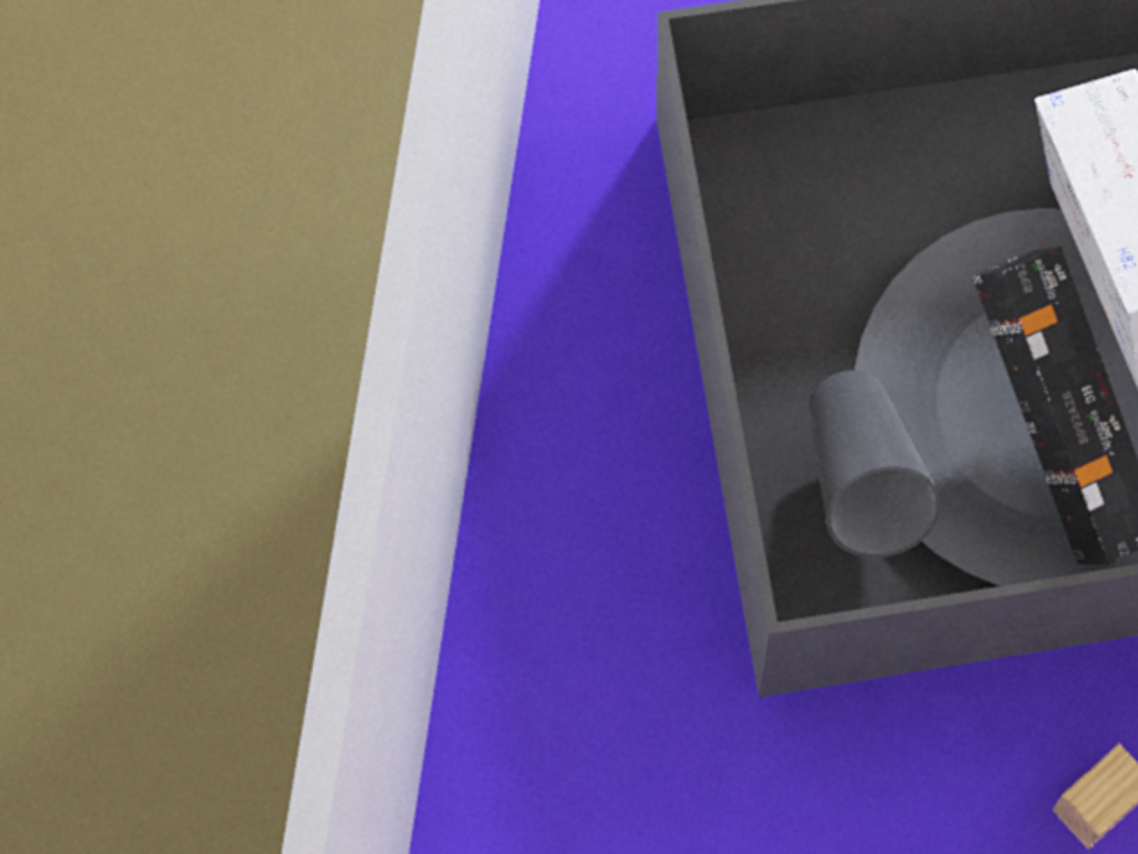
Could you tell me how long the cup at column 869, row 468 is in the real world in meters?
Around 0.12 meters long.

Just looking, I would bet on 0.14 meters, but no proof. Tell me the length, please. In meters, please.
Roughly 0.12 meters at its longest.

